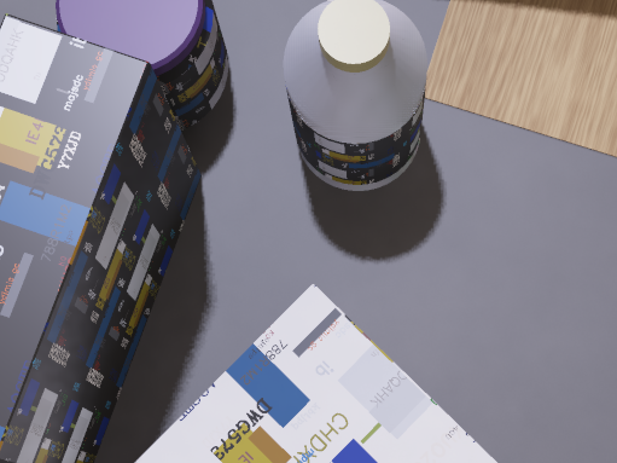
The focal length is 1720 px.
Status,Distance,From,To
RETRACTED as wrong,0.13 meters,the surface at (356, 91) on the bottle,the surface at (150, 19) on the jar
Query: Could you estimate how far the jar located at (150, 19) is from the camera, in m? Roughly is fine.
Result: Approximately 0.78 meters.
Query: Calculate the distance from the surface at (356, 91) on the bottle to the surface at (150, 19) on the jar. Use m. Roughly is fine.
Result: Approximately 0.11 meters.
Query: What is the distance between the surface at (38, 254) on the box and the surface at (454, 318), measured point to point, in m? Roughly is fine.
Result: Approximately 0.27 meters.
